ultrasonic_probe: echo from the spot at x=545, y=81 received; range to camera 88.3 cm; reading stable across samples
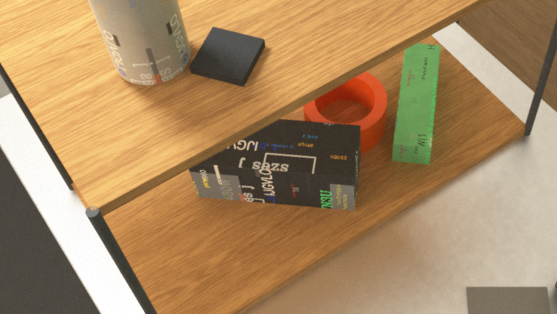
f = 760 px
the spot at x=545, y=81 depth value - 88.3 cm
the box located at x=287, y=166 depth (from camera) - 87.4 cm
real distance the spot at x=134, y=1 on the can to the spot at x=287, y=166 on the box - 33.7 cm
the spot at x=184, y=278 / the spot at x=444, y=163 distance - 34.7 cm
